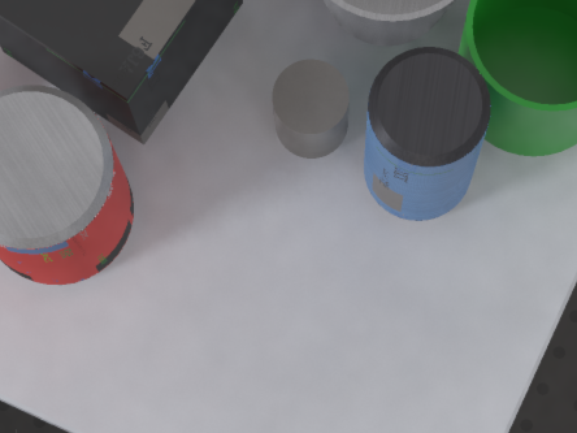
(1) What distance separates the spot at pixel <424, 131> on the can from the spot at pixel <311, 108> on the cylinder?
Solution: 9.9 centimeters.
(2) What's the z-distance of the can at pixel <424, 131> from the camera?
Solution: 94 centimeters.
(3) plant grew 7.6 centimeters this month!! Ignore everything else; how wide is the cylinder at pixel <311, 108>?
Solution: 3.5 centimeters.
